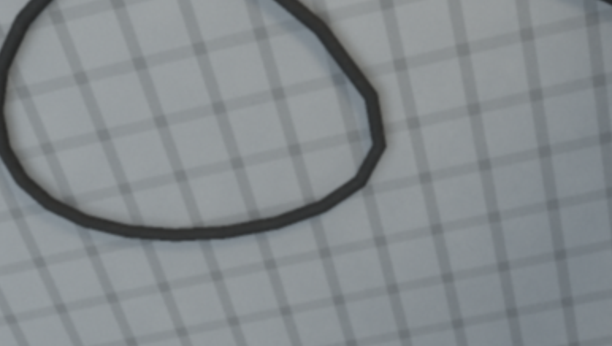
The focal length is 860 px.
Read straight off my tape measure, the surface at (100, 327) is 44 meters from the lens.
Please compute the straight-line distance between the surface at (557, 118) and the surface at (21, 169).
about 0.165 meters
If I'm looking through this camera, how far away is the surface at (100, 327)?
That 44 meters doesn't fit this picture. I'd estimate 0.295 meters.
